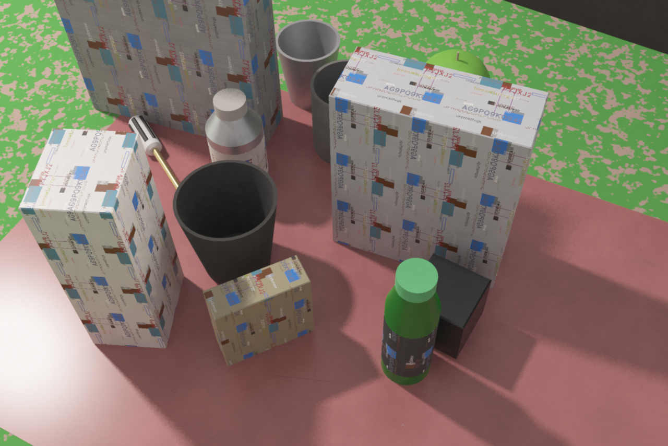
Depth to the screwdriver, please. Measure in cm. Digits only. 77.7
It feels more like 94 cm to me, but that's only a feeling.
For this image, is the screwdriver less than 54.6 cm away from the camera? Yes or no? No
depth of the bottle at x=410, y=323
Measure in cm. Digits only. 55
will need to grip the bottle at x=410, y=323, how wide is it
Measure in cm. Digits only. 4
